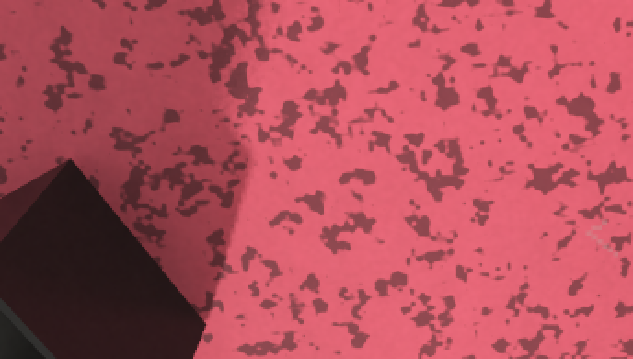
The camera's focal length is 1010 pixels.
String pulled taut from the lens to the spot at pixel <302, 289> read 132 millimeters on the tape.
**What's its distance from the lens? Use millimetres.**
132

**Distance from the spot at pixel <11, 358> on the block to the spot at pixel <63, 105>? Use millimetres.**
32

